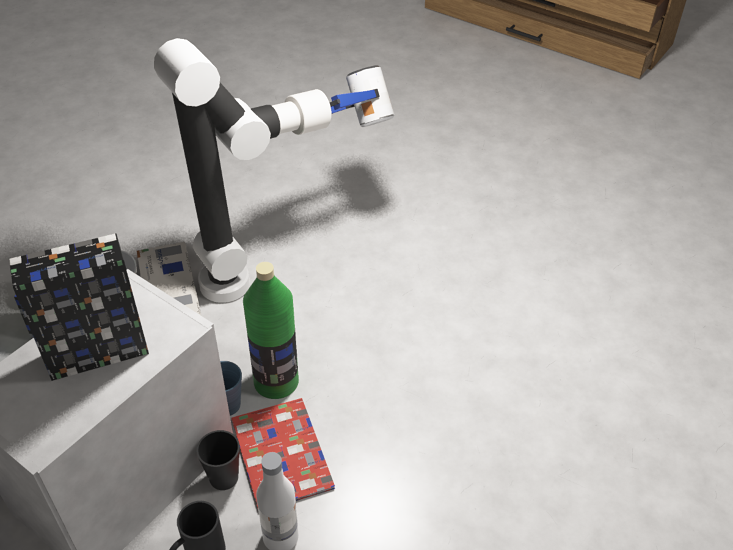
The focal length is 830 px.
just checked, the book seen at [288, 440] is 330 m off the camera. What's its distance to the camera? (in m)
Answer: Roughly 1.5 m. The 330 m figure must have the wrong number or unit.
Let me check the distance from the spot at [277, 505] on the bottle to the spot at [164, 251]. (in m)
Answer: approx. 0.8 m
